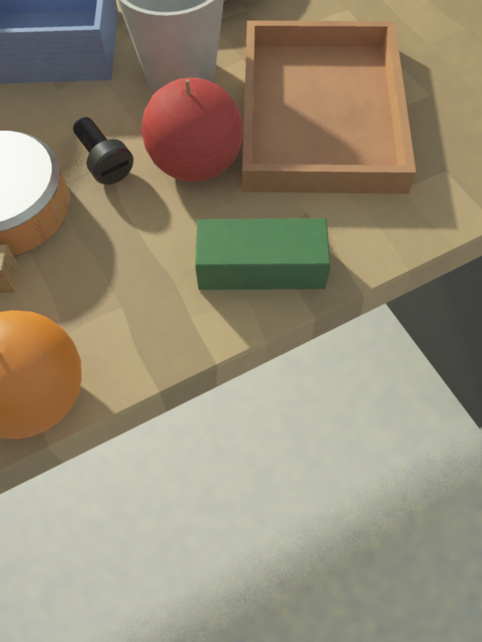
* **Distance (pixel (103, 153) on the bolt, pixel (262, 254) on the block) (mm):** 130
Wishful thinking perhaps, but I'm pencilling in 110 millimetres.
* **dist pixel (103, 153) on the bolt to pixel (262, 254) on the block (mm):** 130
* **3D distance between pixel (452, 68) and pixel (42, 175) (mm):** 322
